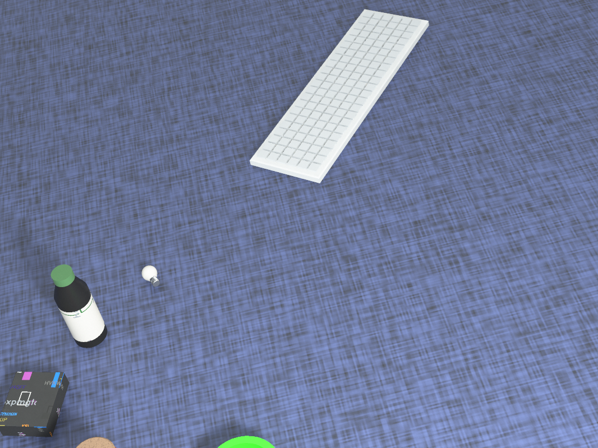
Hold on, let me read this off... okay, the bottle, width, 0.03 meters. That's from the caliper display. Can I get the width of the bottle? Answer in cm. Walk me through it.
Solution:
Real size ~ 3.0 cm (given)
So the width is 3.0 cm.
